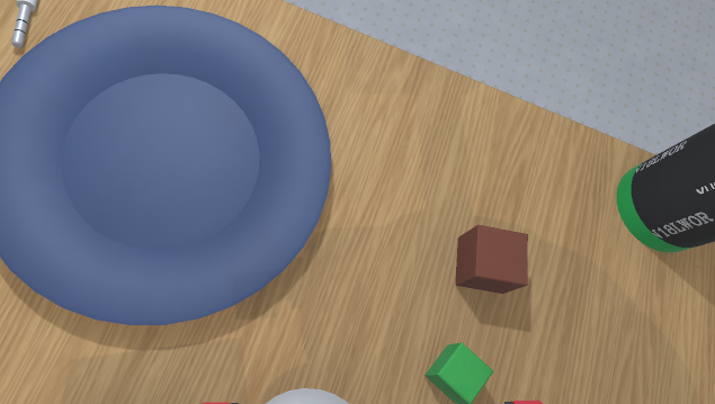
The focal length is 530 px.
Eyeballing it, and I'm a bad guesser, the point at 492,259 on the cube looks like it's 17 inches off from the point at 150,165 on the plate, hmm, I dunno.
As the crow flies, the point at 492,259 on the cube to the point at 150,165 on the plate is 8.4 inches.
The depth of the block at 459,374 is 11.8 inches.
